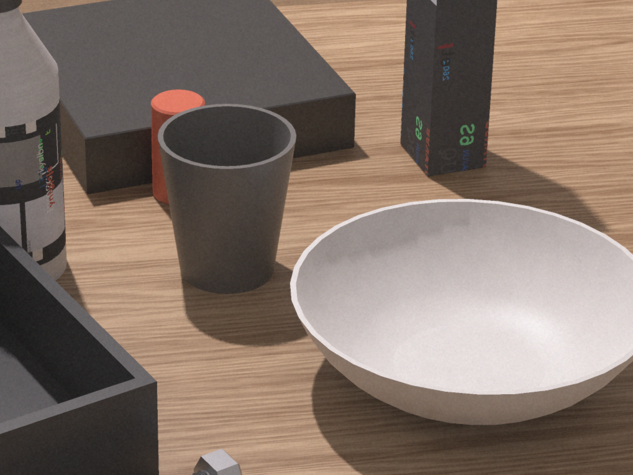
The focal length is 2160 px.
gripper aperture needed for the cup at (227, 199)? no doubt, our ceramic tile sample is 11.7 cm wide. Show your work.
Distance ≈ 119.4 cm
Edges: (169, 208), (287, 188)
Size in pixels = √((287 - 169)² + (208 - 188)²) = 120 px
True size = distance · size in pixels / focal length = 119.4 · 120 / 2160 = 6.6 cm
